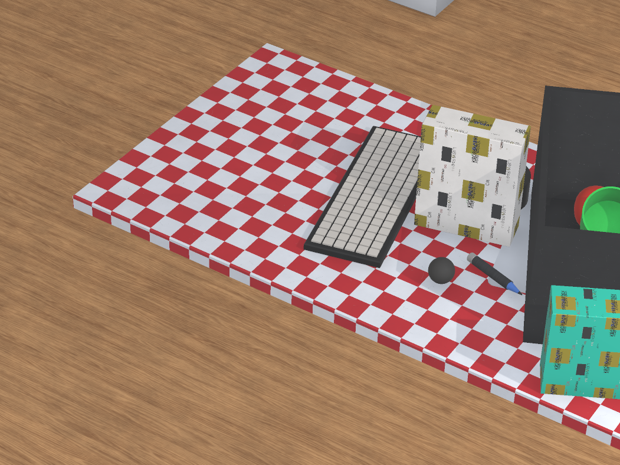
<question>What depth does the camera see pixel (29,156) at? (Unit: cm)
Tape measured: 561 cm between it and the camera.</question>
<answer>561 cm</answer>
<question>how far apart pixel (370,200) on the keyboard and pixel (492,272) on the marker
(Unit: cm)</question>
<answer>36 cm</answer>
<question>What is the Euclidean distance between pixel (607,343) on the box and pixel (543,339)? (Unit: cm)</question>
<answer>16 cm</answer>
